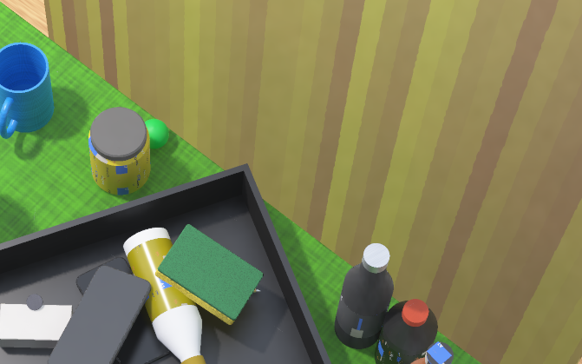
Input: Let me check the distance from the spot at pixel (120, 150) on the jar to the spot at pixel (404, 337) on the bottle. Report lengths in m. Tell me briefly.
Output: Estimated: 0.43m.
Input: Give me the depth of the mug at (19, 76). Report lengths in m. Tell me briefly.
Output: About 2.3m from the camera.
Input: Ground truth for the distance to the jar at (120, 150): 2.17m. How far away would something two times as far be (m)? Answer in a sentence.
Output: That comes to 4.34m.
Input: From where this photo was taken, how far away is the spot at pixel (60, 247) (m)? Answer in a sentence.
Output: That's 2.2m.
